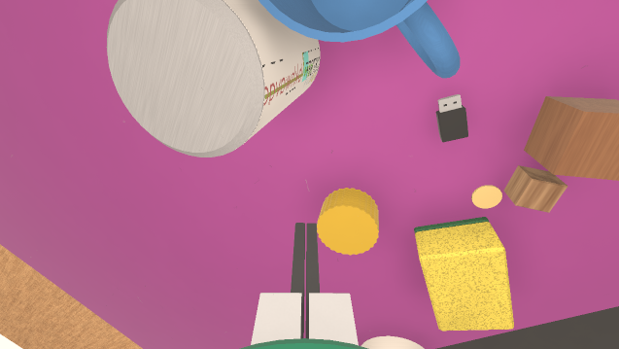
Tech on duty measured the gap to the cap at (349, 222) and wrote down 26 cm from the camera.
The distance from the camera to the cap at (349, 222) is 26 cm.
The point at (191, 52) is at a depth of 11 cm.
